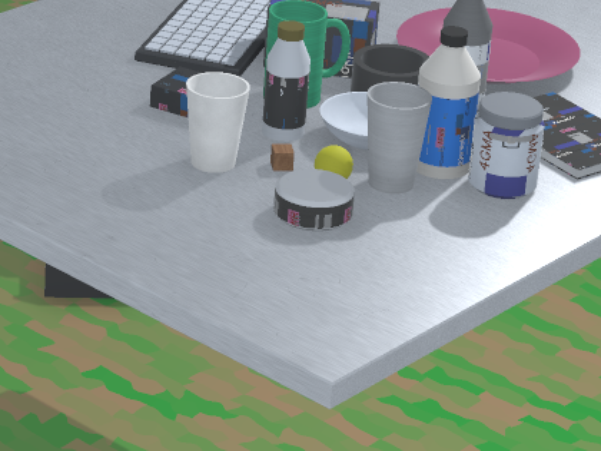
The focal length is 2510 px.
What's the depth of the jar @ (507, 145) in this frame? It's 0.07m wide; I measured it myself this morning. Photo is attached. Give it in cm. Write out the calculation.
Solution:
Physical size ≈ 7.0 cm (as stated)
Edges: (473, 141), (540, 149)
Apparent size = √((540 − 473)² + (149 − 141)²) = 67 px
Distance from the camera = focal length × physical size ÷ apparent size = 2510 × 7.0 ÷ 67 = 262.2 cm
